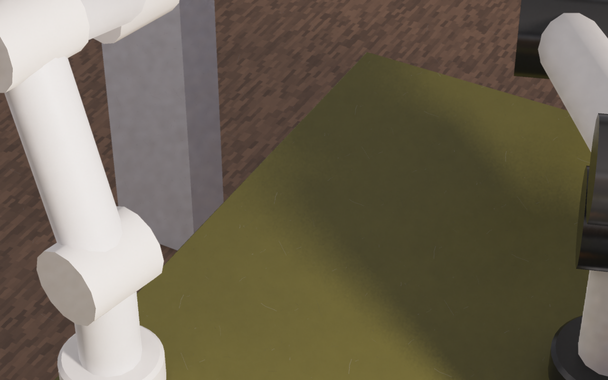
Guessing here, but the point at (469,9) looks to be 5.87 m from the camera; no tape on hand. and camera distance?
3.34 m
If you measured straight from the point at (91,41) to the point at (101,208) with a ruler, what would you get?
2.05 m
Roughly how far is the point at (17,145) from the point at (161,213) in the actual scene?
0.45 m
